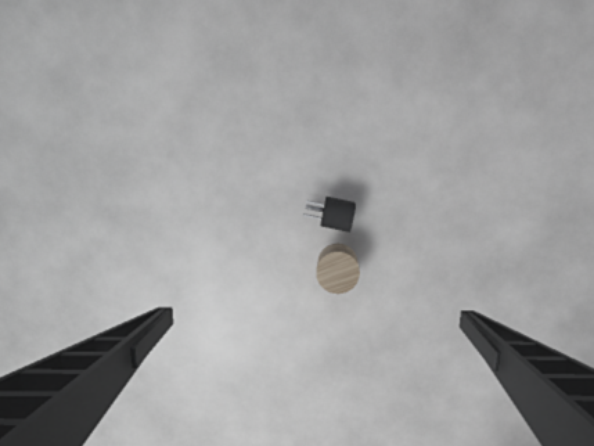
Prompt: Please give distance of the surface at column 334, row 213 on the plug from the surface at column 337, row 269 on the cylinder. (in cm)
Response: 5.1 cm.

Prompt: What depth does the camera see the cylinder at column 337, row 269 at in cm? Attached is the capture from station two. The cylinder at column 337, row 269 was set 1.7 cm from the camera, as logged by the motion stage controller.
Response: I think there's been a mix-up: it looks like 38.5 cm, not 1.7 cm.

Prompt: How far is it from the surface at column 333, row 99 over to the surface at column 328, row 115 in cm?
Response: 1.5 cm.

